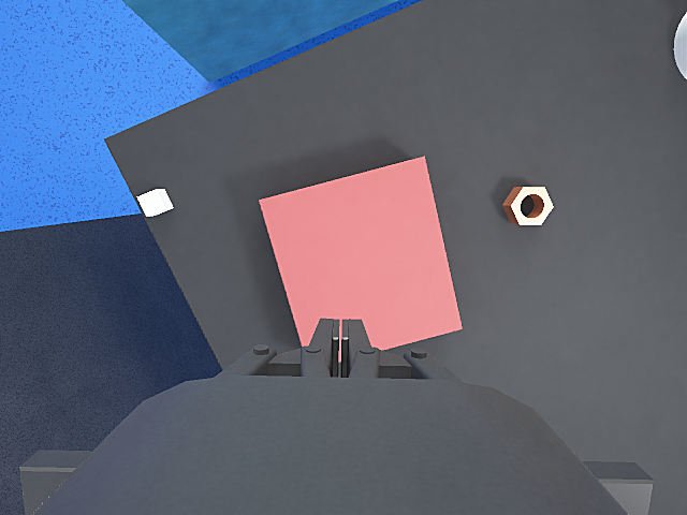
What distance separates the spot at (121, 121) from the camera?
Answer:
about 122.5 cm
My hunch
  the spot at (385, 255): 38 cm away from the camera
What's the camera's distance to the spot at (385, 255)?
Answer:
about 38.6 cm
